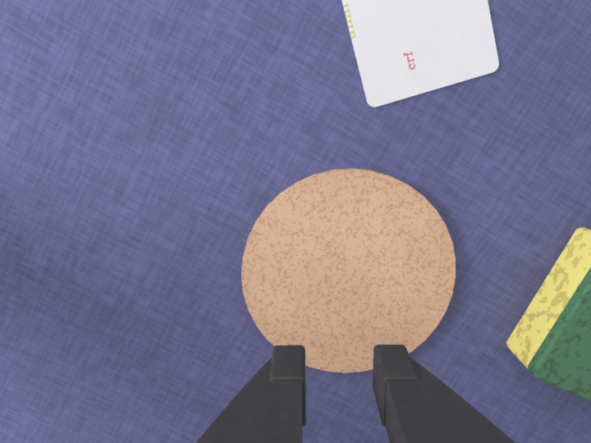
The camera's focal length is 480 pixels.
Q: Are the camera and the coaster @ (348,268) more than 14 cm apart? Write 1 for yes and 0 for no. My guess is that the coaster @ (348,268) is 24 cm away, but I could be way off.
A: 1
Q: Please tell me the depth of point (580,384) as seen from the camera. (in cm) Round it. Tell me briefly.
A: Estimated at 19 cm.
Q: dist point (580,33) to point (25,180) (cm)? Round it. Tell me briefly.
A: 23 cm
